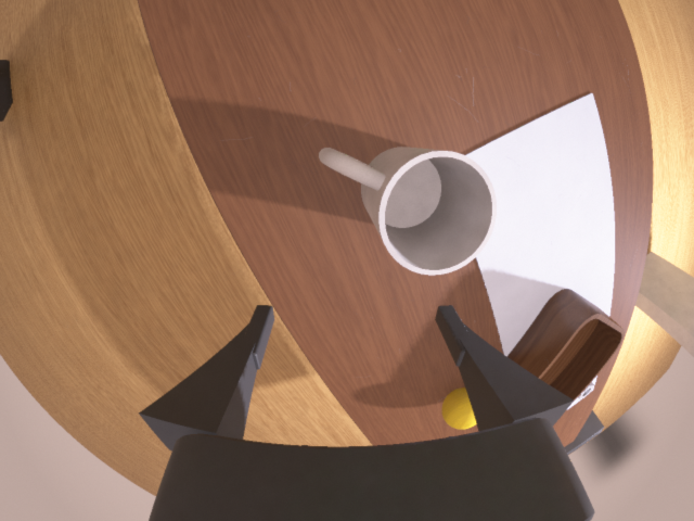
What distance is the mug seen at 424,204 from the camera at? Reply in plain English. In camera coordinates, the mug seen at 424,204 has a depth of 212 millimeters.
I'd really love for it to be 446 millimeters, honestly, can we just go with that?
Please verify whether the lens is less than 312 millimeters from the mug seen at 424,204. Yes.
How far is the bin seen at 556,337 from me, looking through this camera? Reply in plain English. The depth at the bin seen at 556,337 is 237 millimeters.
